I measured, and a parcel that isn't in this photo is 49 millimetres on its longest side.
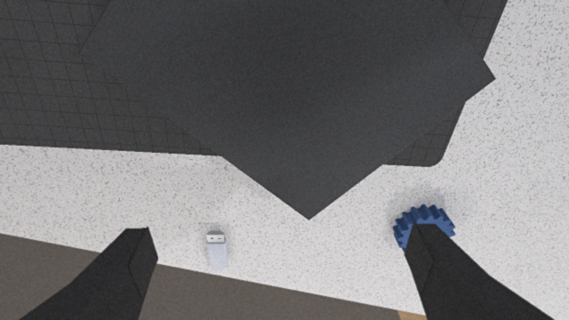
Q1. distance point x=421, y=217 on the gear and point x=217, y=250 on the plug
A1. 170 millimetres

